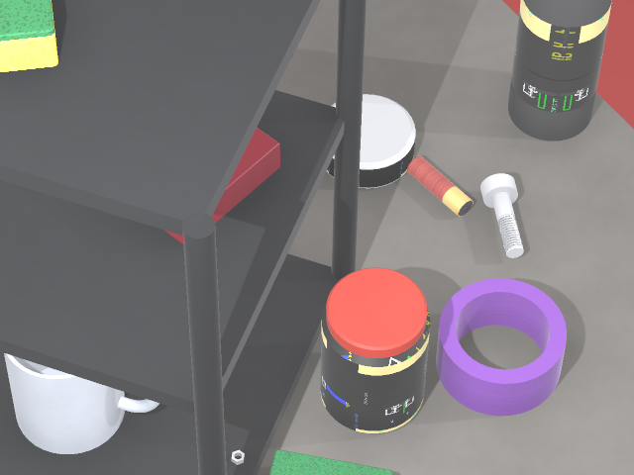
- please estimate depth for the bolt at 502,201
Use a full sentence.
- In camera coordinates, the bolt at 502,201 has a depth of 1.87 m.
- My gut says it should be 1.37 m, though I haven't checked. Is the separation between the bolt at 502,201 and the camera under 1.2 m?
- no
